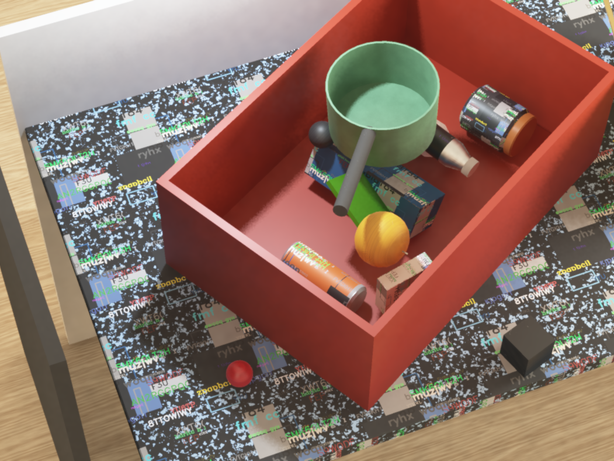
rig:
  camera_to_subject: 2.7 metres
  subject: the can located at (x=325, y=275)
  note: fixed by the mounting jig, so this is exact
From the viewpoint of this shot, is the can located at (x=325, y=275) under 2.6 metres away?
No.
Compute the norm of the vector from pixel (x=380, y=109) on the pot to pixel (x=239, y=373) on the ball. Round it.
0.5 metres.
